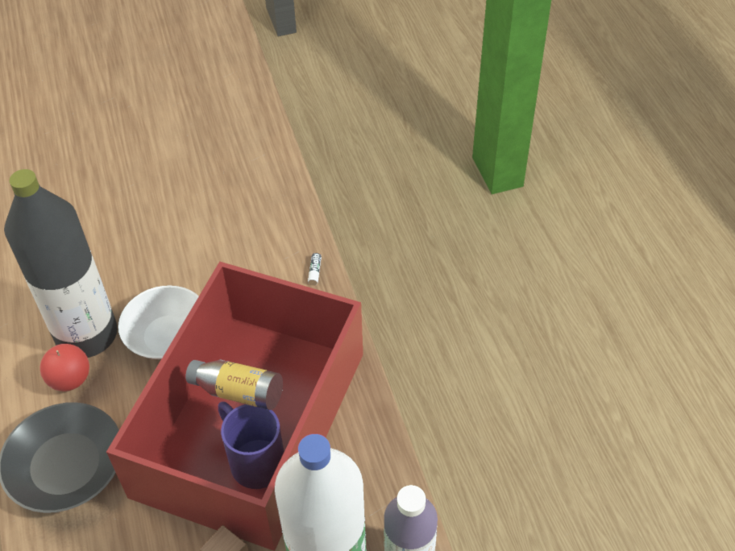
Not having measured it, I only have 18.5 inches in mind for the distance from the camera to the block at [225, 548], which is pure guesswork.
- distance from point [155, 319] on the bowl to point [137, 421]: 9.6 inches.
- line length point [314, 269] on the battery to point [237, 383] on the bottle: 11.7 inches.
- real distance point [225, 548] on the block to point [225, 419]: 6 inches.
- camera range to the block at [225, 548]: 46.2 inches.
